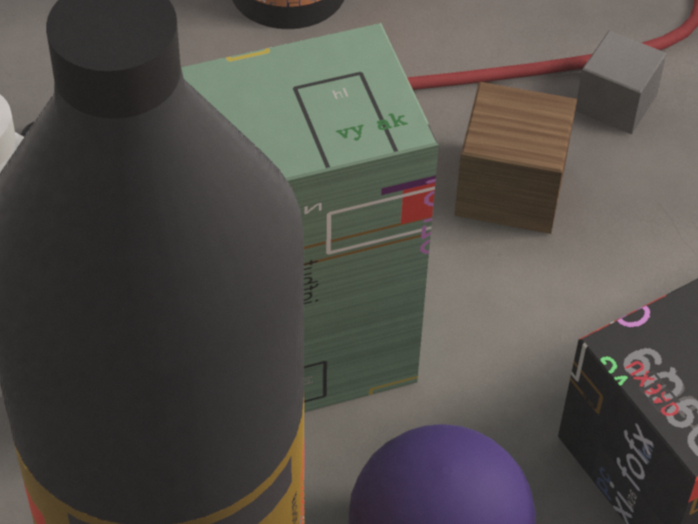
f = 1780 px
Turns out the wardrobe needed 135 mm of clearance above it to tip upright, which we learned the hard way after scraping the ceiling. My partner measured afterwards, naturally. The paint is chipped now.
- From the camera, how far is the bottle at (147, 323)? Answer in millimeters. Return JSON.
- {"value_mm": 439}
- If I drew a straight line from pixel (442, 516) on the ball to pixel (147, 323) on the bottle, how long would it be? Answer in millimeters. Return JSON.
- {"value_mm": 206}
